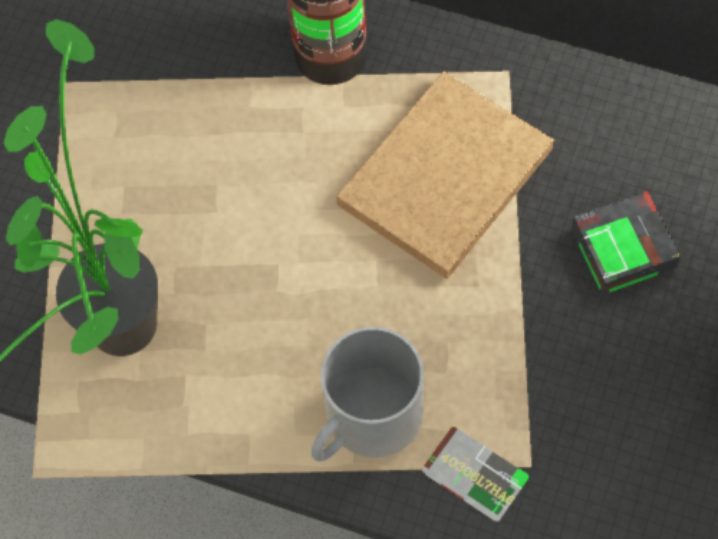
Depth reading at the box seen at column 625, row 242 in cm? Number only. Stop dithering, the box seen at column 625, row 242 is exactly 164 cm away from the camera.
164
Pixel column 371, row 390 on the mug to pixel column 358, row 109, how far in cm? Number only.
33
